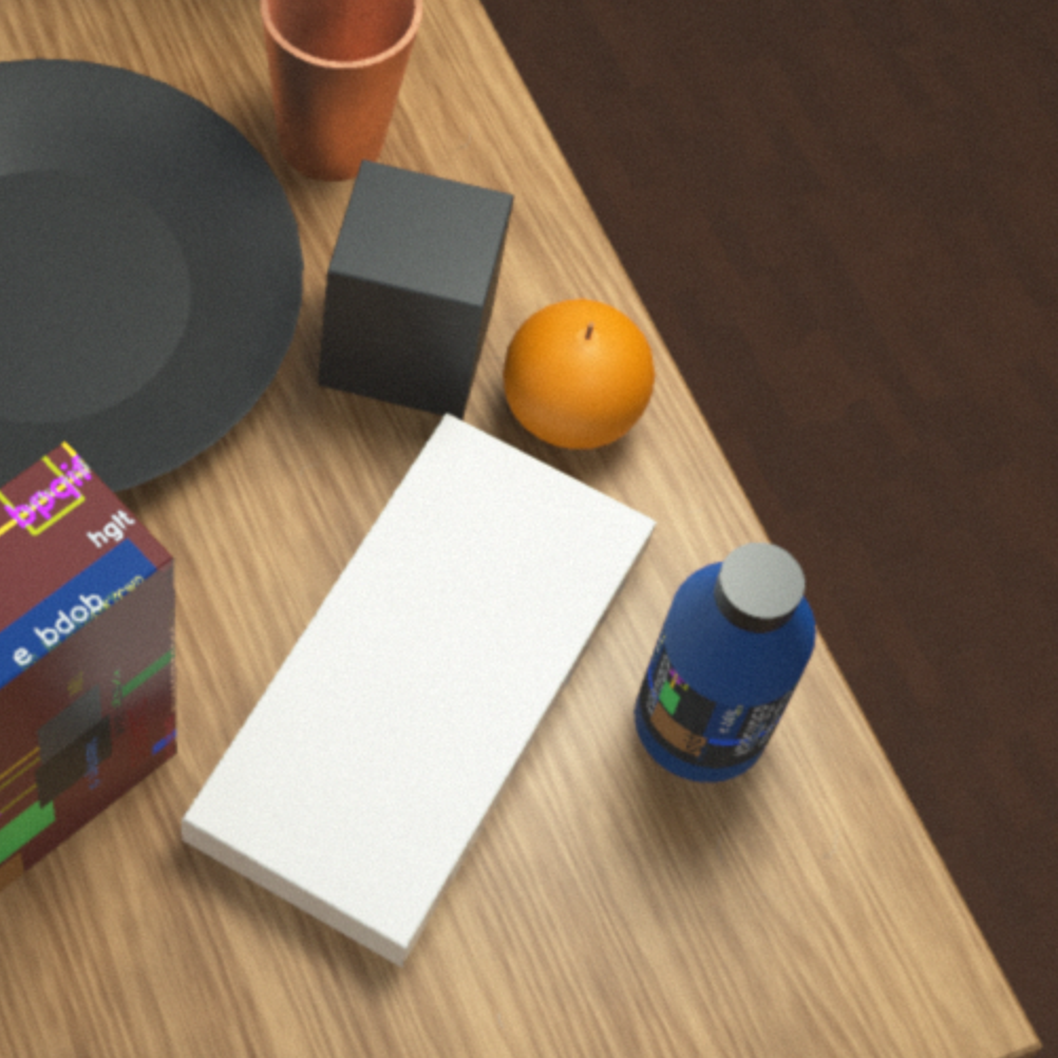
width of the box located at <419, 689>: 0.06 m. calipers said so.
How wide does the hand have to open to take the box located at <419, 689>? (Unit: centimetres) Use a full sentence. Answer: Measured across, the box located at <419, 689> comes to 6 centimetres.
